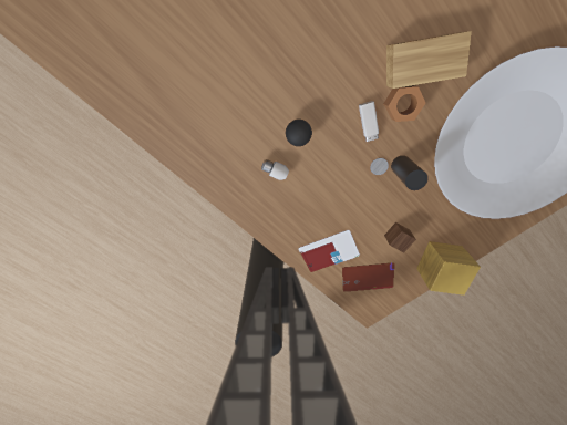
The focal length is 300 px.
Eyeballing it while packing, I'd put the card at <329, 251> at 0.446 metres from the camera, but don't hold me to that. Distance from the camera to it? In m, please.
It's about 0.487 metres away.
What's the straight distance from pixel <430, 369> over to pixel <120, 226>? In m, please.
roughly 1.665 metres
